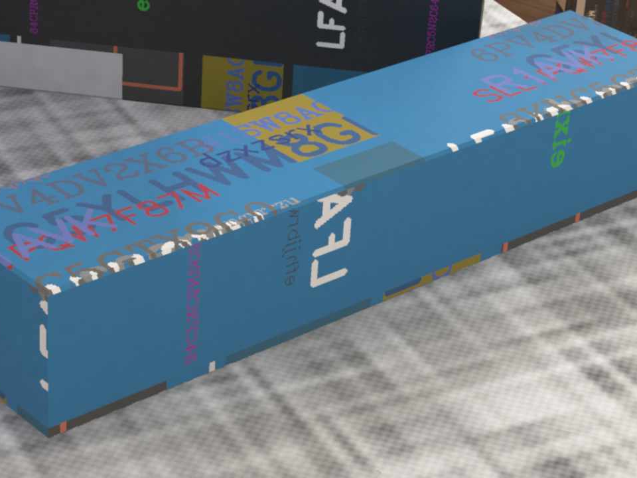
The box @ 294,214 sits 0.44 m from the camera.
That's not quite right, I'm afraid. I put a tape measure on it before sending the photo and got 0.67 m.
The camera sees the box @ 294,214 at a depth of 0.67 m.
